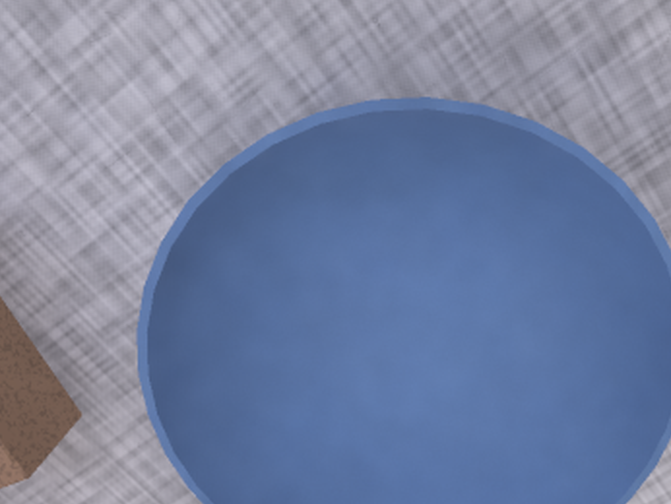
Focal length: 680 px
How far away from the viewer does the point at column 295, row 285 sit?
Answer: Close to 242 millimeters.
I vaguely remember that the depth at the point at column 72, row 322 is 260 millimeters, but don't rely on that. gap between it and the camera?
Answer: It's 262 millimeters away.
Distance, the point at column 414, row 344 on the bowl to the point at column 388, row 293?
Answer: Estimated: 22 millimeters.
